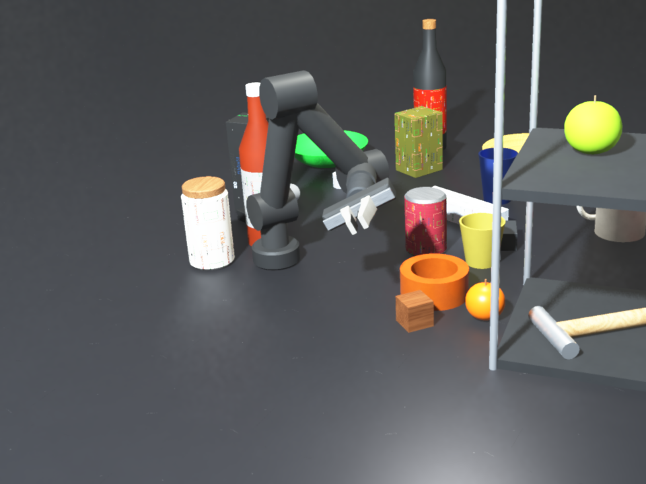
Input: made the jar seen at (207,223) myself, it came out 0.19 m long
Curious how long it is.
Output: 0.19 m
